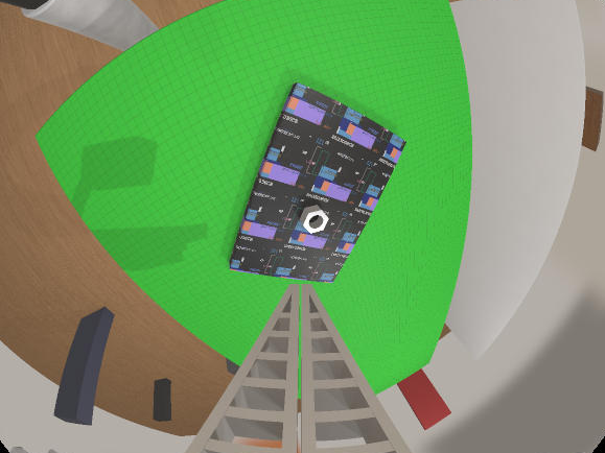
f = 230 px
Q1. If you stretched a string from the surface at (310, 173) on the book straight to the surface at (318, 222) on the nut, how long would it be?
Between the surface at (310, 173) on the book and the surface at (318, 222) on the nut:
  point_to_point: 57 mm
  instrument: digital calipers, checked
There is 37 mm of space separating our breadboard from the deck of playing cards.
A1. 57 mm.

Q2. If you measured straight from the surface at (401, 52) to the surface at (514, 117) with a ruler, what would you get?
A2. Approx. 383 mm.

